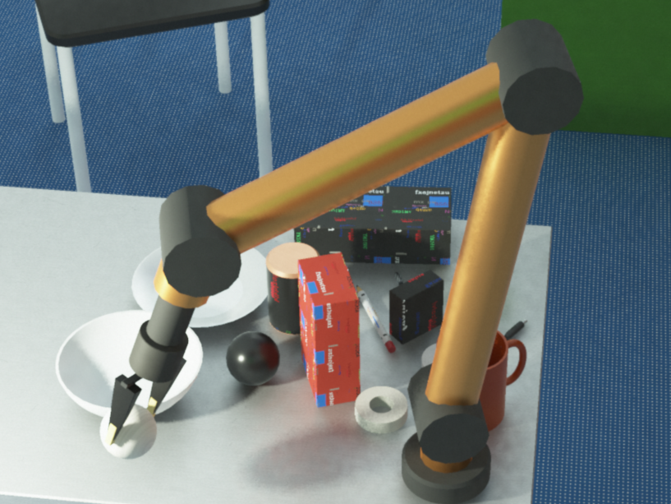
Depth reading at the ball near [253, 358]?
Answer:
7.5 feet.
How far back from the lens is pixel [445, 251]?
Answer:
8.2 feet.
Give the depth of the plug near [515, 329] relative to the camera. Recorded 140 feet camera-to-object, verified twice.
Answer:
140 feet can't be right. It looks like about 7.8 feet.
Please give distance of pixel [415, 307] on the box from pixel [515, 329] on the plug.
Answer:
0.5 feet.
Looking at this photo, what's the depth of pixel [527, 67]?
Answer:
5.8 feet.
